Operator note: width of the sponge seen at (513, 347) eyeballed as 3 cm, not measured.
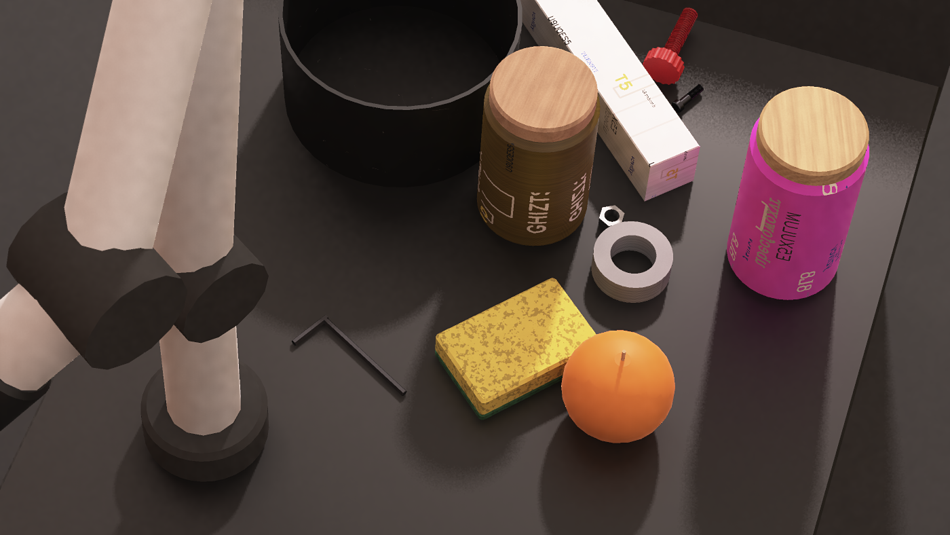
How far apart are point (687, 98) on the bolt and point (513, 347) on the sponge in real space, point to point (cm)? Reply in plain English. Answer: 26 cm or so.
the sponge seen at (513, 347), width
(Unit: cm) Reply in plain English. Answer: Probably around 7 cm.
